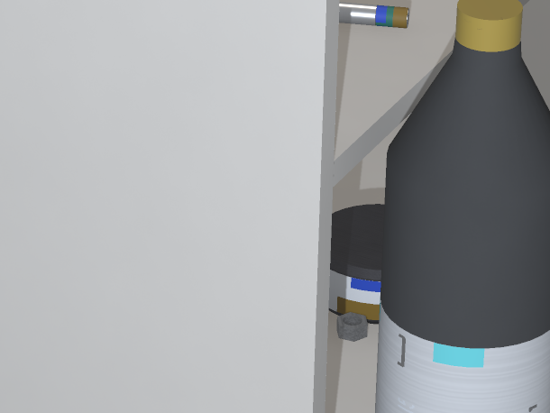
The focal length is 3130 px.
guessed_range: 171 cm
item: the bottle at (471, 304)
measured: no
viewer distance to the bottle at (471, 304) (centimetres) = 145
